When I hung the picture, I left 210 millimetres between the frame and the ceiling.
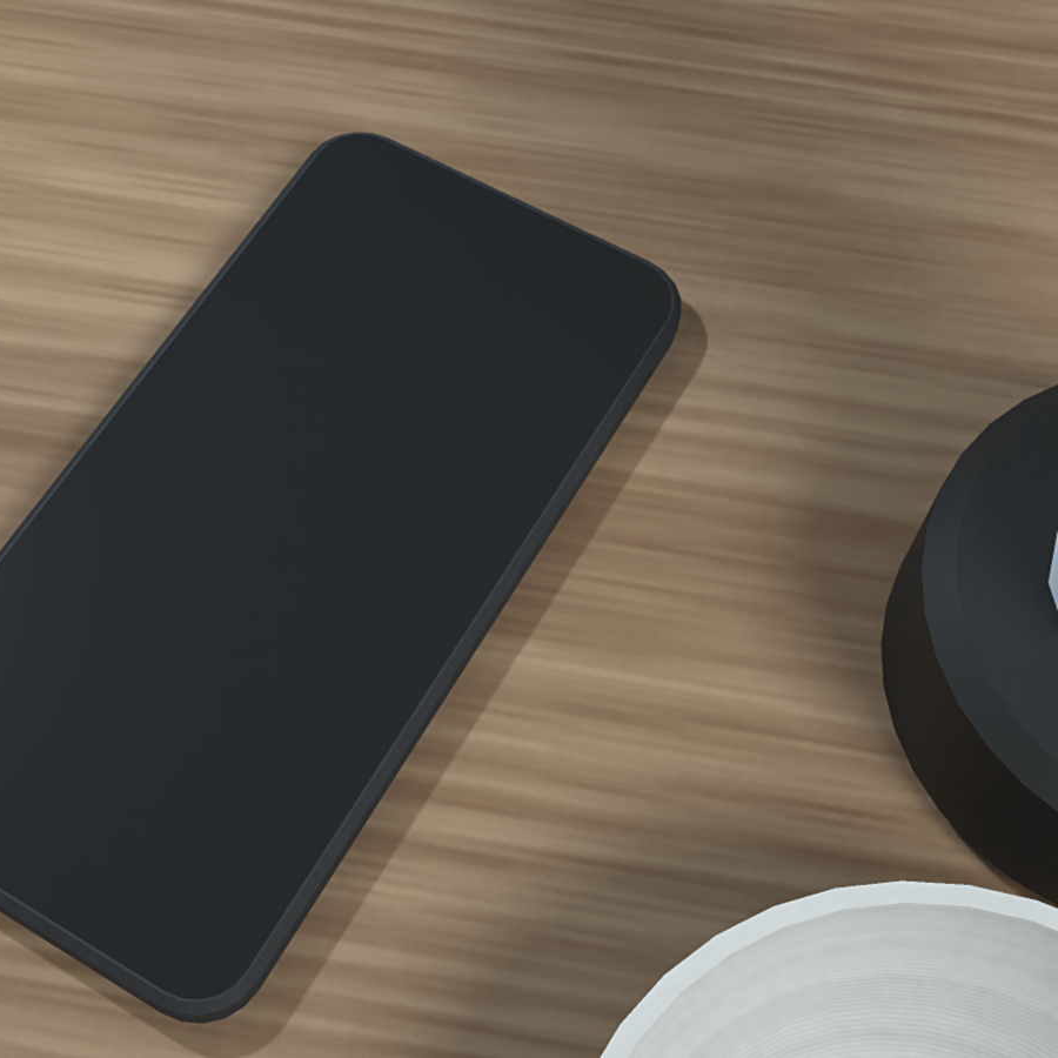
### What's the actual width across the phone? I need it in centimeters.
7.5 cm

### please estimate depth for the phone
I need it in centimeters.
31.9 cm

